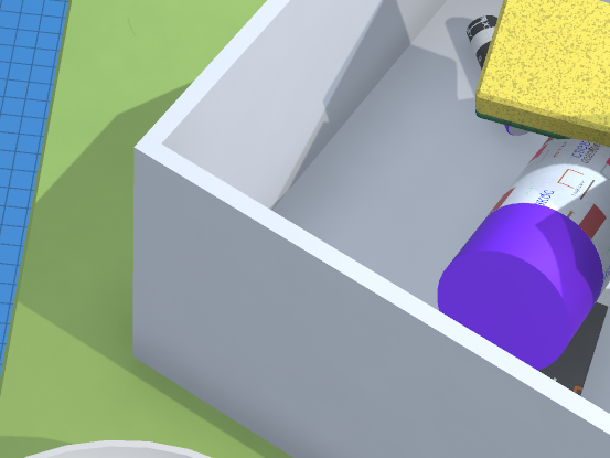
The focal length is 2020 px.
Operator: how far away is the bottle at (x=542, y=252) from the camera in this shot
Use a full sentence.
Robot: The camera sees the bottle at (x=542, y=252) at a depth of 82.7 cm.
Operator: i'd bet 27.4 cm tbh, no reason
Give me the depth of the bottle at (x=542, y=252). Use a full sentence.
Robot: The distance between the lens and the bottle at (x=542, y=252) is 82.7 cm.
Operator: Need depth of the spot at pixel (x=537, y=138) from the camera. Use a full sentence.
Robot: The spot at pixel (x=537, y=138) is at a depth of 102.5 cm.
